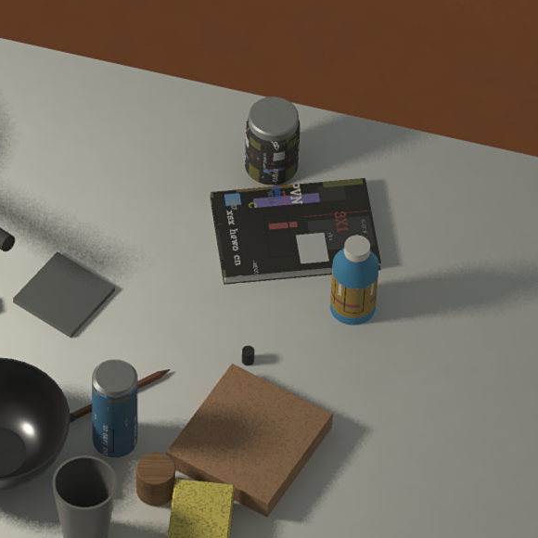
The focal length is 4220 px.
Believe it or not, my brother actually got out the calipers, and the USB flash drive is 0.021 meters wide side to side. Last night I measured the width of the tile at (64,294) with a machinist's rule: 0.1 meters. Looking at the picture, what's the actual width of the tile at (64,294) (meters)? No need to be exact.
0.1 meters wide.
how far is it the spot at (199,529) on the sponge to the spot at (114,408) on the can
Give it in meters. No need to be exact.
It comes to 0.2 meters.
